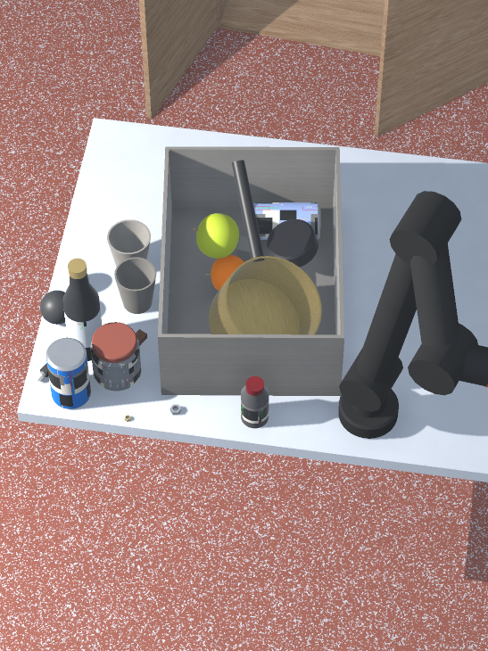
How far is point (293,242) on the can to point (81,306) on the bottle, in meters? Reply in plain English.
In the real scene, point (293,242) on the can and point (81,306) on the bottle are separated by 0.4 meters, point to point.
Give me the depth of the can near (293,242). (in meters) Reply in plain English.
The camera sees the can near (293,242) at a depth of 3.43 meters.
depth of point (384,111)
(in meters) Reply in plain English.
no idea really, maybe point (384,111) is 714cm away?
Seen from the camera, point (384,111) lies at a depth of 4.66 meters.
